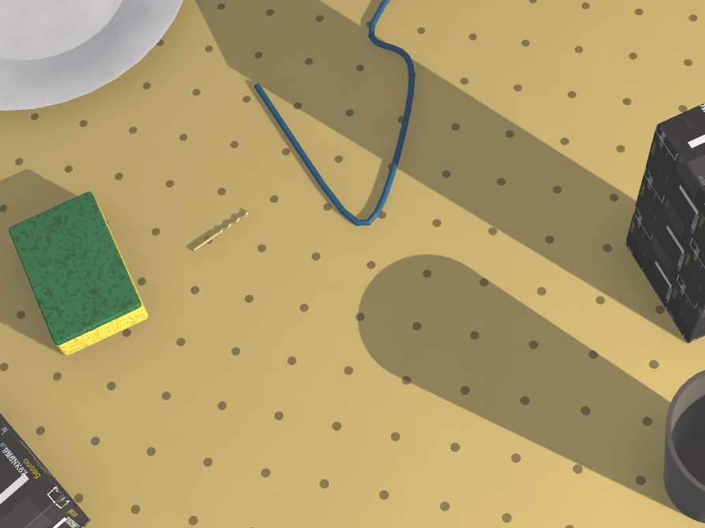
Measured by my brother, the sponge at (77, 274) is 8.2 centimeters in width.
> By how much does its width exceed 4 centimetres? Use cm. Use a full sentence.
That would be 4.2 centimetres.
